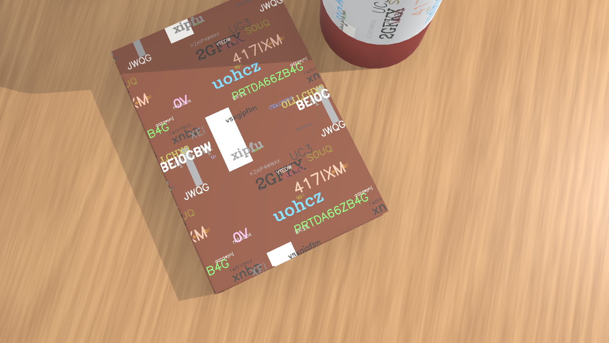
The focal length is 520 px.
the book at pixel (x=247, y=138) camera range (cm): 33.1
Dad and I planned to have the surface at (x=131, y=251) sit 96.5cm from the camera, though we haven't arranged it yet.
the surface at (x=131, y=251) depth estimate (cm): 34.3
